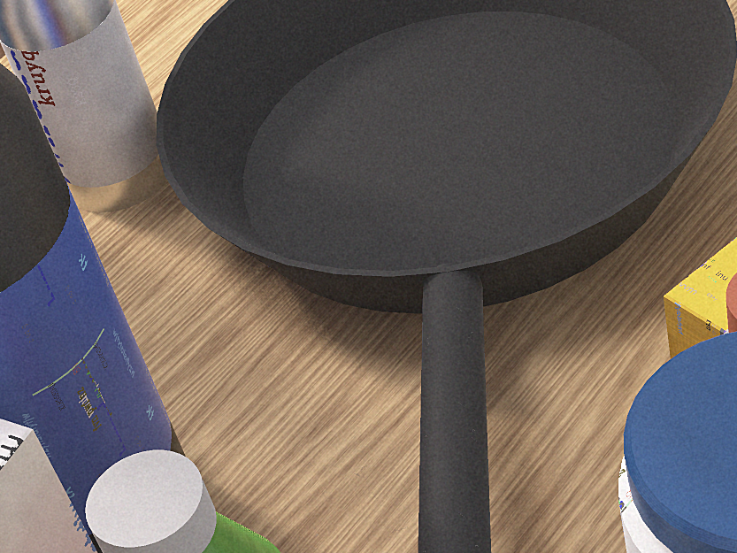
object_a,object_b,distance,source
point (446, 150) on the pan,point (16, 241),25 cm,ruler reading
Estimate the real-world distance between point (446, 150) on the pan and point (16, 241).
It comes to 25 cm.
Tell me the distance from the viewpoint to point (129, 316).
The camera is 62.9 cm from point (129, 316).
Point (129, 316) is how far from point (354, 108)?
Straight line: 13 cm.
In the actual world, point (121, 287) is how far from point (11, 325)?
19.1 cm
